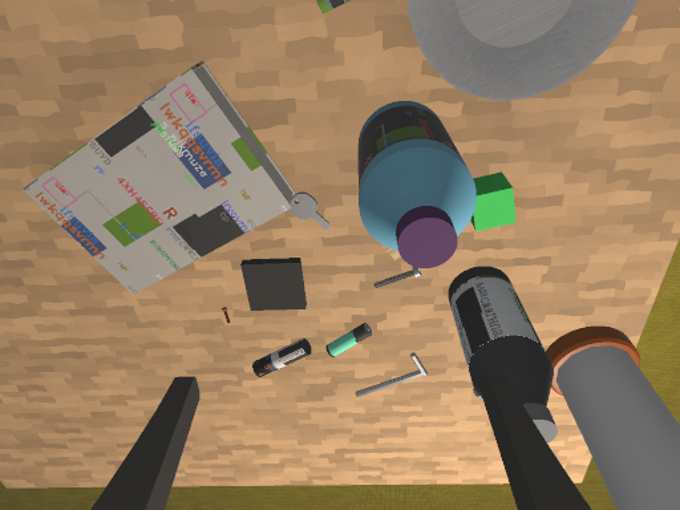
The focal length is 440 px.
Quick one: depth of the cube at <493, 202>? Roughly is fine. 13 inches.
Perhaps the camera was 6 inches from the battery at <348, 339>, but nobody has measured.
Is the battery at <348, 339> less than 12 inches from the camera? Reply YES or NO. NO.
